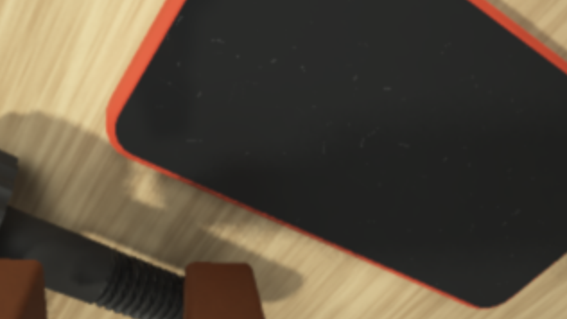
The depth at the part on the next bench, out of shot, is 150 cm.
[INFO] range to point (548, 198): 18 cm
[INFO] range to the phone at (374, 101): 14.6 cm
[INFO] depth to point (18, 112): 12.9 cm
